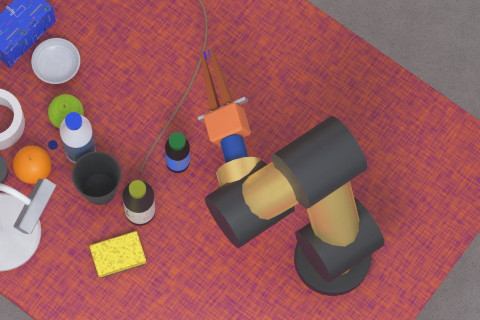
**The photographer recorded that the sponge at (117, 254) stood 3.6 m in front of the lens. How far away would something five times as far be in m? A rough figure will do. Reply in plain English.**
It works out to 18 m.

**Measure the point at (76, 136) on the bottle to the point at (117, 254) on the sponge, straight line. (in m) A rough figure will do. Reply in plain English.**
I get 0.3 m.

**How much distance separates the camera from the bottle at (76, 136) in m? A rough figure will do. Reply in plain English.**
The camera is 3.5 m from the bottle at (76, 136).

